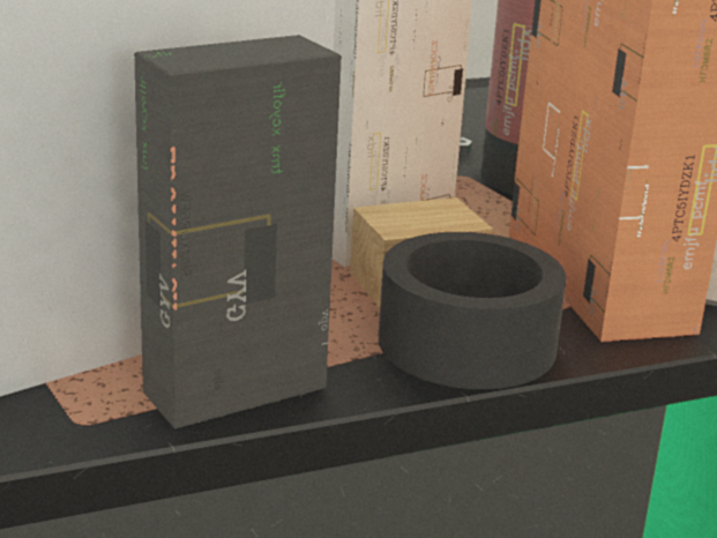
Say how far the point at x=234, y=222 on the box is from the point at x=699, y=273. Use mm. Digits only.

287

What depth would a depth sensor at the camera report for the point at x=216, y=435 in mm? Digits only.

608

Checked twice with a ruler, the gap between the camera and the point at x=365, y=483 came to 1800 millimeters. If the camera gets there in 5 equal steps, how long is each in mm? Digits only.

360

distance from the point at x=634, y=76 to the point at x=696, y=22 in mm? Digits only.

42

